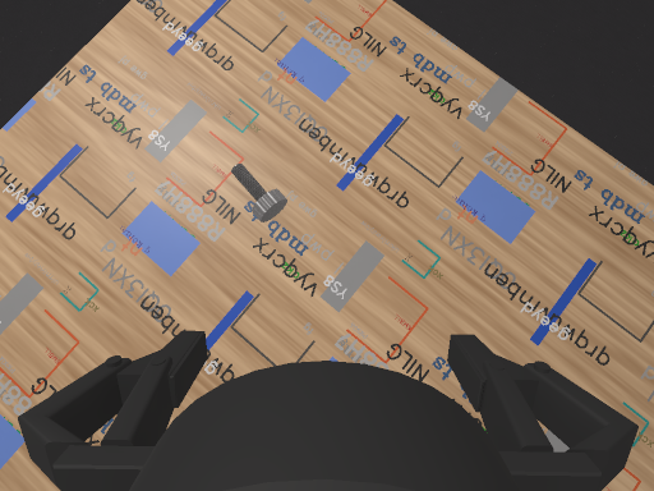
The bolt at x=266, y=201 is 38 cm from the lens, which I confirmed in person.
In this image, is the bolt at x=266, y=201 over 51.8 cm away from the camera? no
